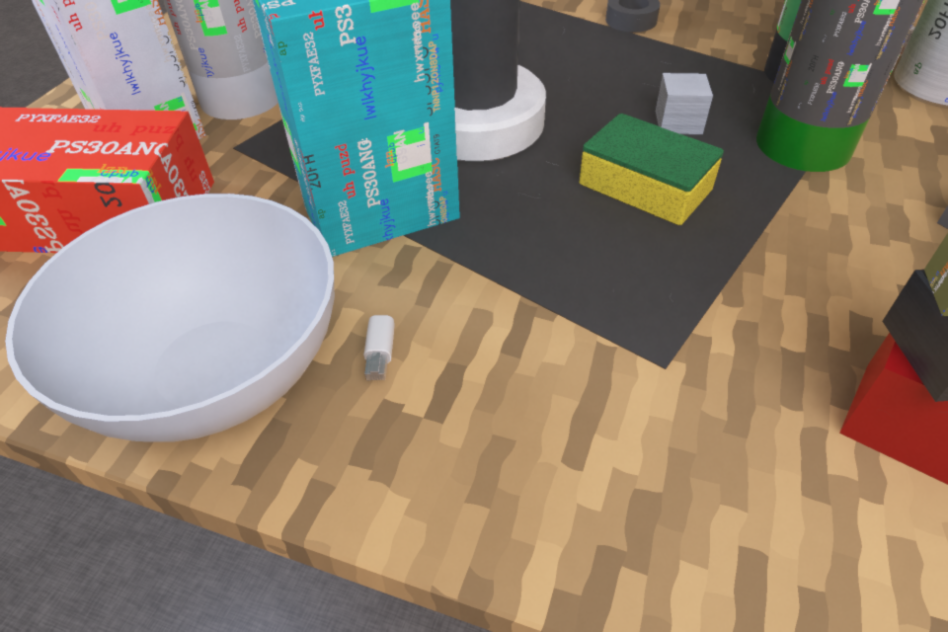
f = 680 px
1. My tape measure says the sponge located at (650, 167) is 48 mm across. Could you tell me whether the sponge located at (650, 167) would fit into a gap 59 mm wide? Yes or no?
yes
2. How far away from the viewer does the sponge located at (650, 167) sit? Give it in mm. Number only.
356
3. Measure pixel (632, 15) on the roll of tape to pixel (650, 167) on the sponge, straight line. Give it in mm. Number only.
216
